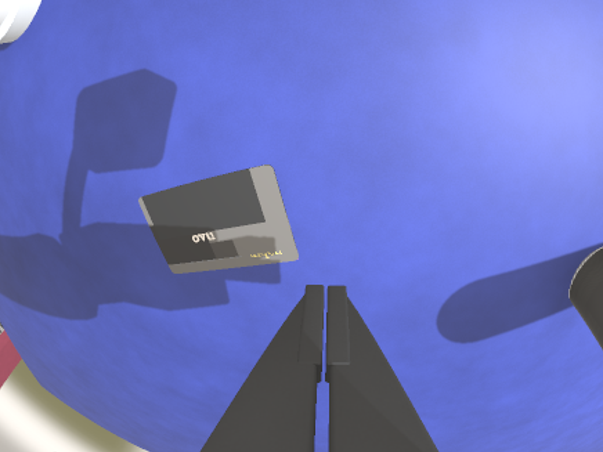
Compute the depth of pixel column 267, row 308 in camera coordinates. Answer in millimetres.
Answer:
~181 mm
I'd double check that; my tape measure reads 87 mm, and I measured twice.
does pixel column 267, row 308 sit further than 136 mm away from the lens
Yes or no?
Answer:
no
